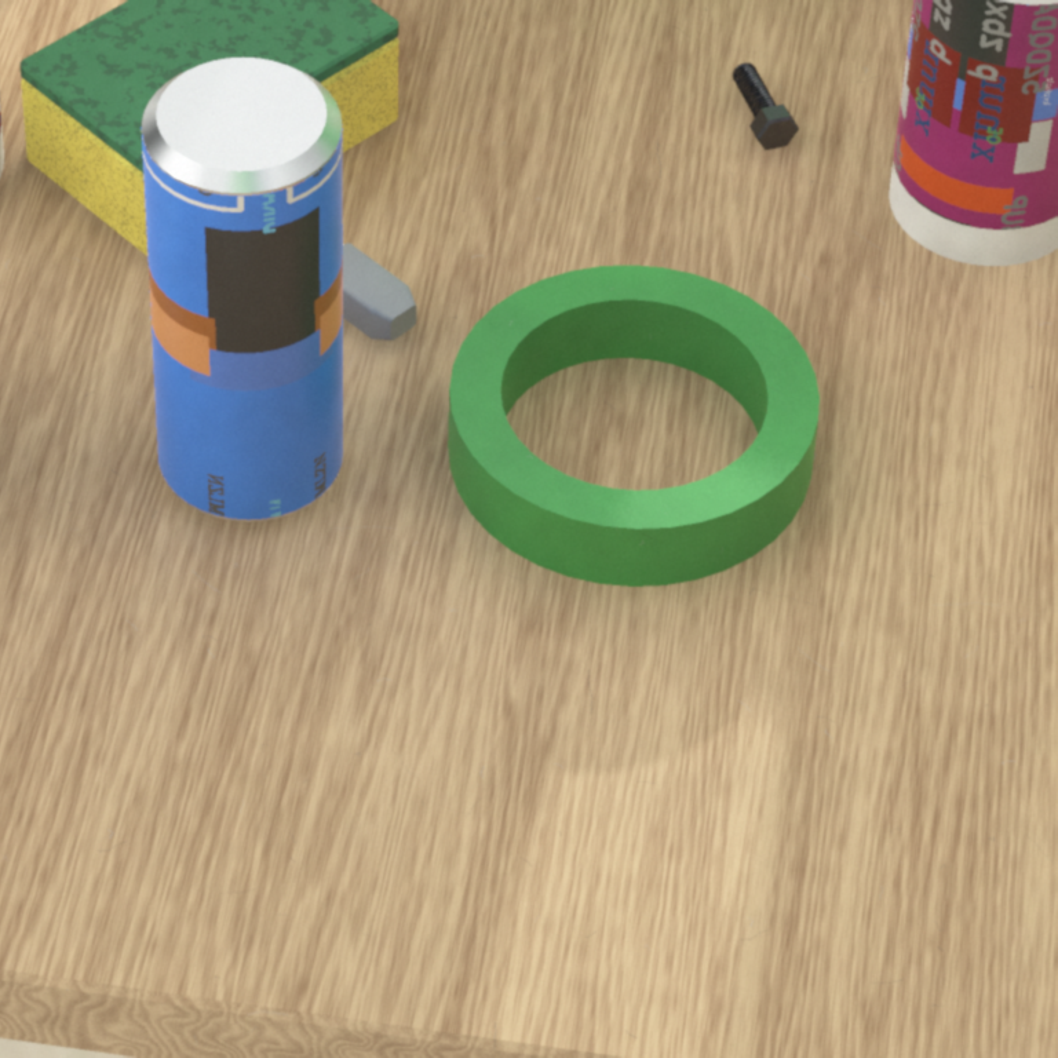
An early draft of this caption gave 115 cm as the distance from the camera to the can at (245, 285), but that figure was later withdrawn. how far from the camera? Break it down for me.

True span ≈ 5.2 cm
Endpoints: (150, 289), (342, 289)
Span in pixels = 342 - 150 = 192 px
Focal length ≈ 4100 px
Distance = focal length · true span / span in pixels = 4100 · 5.2 / 192 = 111.0 cm
